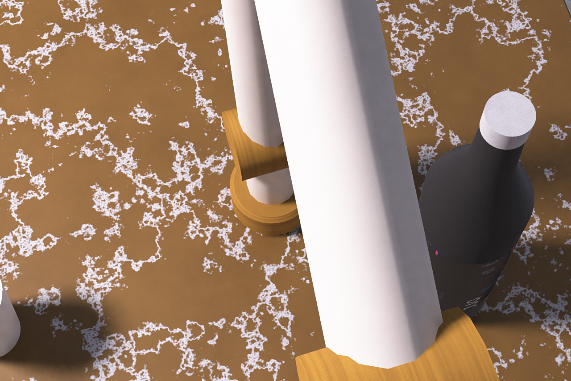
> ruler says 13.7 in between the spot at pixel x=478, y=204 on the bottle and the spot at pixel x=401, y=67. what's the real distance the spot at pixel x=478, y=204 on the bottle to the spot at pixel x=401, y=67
The distance from the spot at pixel x=478, y=204 on the bottle to the spot at pixel x=401, y=67 is 13.7 in.
